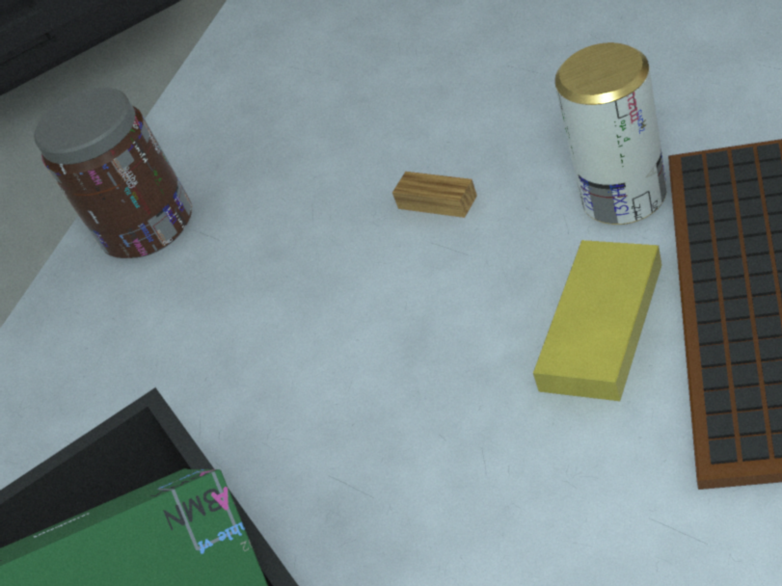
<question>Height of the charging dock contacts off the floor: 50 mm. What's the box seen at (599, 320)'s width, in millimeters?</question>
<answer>61 mm.</answer>
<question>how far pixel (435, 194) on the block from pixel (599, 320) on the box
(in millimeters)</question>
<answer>202 mm.</answer>
